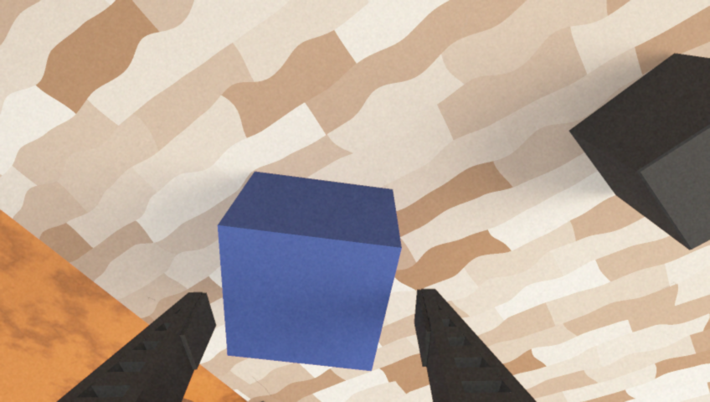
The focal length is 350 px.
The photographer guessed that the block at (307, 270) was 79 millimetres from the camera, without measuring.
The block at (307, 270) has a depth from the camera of 107 millimetres.
